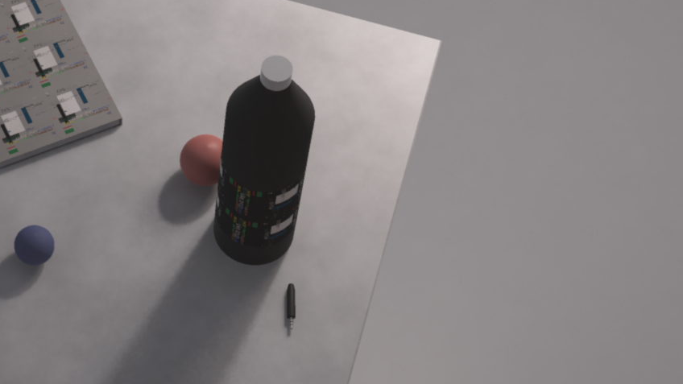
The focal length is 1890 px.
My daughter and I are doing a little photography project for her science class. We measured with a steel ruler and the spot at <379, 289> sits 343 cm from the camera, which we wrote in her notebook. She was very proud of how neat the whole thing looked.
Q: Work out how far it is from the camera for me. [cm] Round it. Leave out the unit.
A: 343
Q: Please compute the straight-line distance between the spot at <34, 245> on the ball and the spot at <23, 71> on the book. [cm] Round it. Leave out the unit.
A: 29
